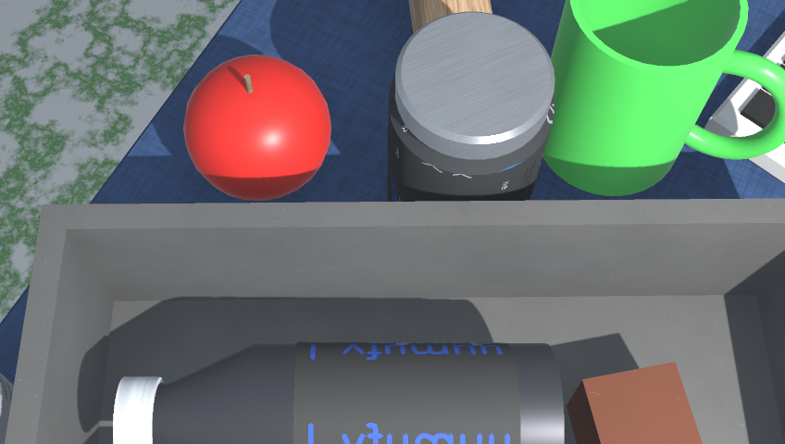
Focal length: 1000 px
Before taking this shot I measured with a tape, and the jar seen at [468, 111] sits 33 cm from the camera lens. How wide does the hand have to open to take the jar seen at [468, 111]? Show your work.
Distance from the camera ≈ 33.0 cm (given)
Endpoints: (388, 106), (554, 106)
Apparent size = 554 − 388 = 166 px
Actual size = distance from the camera × apparent size / focal length = 33.0 × 166 / 1000 = 5.5 cm
